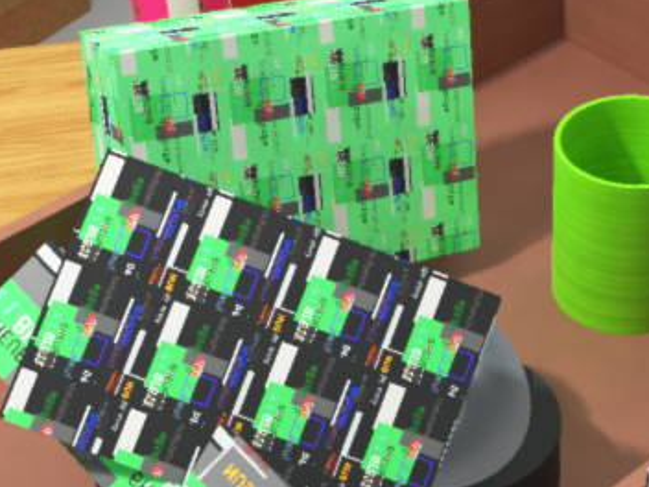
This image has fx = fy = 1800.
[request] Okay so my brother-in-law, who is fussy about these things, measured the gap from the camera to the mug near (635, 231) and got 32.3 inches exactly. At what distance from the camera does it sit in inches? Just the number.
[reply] 32.3
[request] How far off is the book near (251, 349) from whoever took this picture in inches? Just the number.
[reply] 27.8
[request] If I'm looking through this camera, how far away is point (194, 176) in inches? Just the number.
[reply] 32.5
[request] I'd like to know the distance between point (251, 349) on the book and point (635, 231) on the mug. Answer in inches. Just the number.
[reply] 8.3
